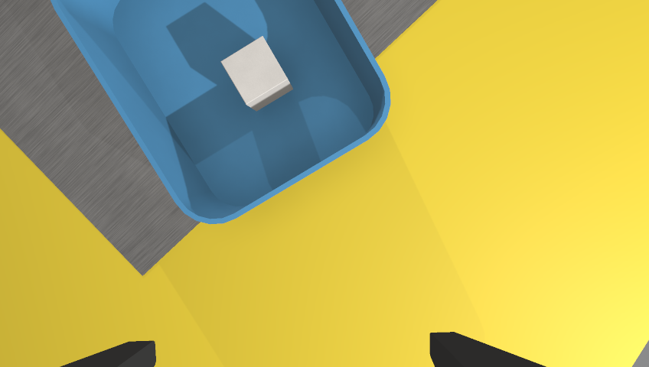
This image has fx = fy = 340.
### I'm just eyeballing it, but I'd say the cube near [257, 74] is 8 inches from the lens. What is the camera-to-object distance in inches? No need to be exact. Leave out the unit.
11

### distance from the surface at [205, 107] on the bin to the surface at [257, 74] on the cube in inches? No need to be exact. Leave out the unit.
3

